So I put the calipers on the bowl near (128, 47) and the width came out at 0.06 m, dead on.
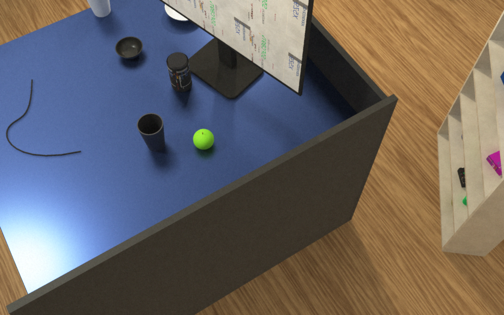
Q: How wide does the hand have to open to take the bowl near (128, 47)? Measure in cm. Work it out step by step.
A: Physical span = 6.0 cm (given)
There's nothing to calculate: the width is 6.0 cm.
